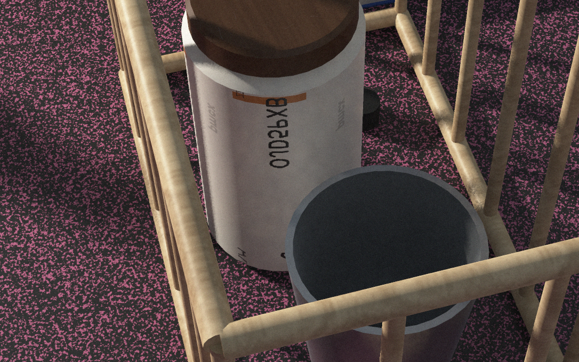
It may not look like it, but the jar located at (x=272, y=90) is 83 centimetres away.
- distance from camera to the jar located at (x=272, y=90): 83 centimetres.
